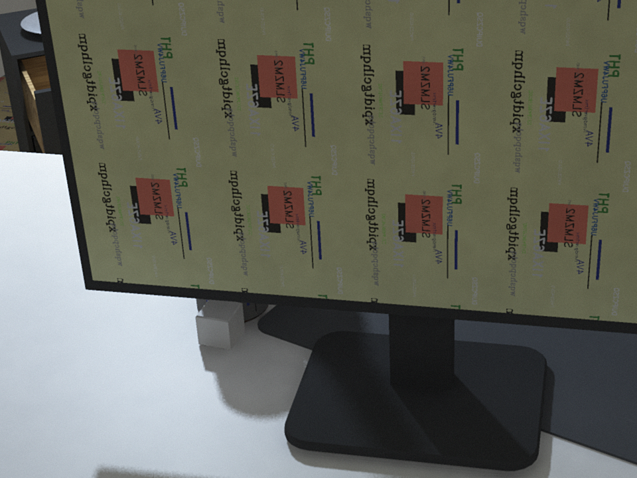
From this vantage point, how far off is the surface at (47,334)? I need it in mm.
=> That's 1224 mm.
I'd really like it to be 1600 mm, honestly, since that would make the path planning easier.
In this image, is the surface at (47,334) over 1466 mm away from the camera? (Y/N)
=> N.
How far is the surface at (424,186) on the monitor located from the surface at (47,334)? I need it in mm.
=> They're about 451 mm apart.
